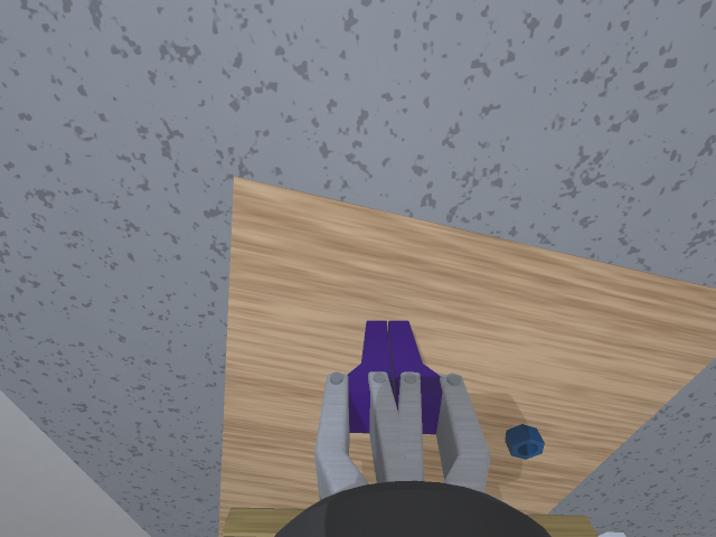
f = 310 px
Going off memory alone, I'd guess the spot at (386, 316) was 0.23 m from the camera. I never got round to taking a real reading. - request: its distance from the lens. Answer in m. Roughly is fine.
~0.16 m
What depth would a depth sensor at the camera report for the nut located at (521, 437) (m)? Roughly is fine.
~0.19 m
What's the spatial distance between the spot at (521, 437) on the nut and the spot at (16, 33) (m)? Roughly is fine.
~0.3 m
